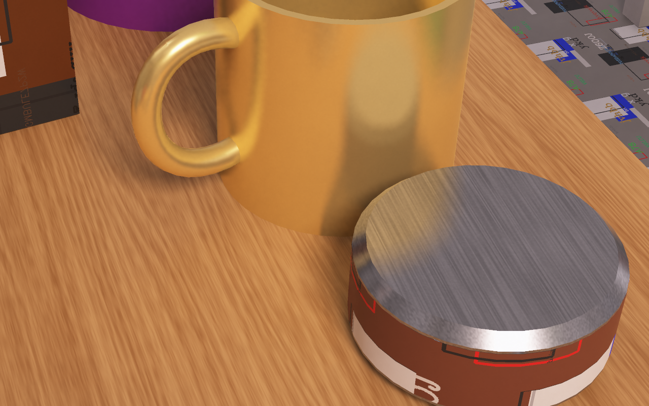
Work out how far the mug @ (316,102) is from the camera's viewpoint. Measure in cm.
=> 38.2 cm
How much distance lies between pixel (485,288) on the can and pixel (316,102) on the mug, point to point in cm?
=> 8.3 cm
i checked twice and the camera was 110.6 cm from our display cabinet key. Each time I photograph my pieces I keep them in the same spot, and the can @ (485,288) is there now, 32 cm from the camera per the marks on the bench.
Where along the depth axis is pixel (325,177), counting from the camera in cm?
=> 36.9 cm
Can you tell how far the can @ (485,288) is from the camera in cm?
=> 32 cm
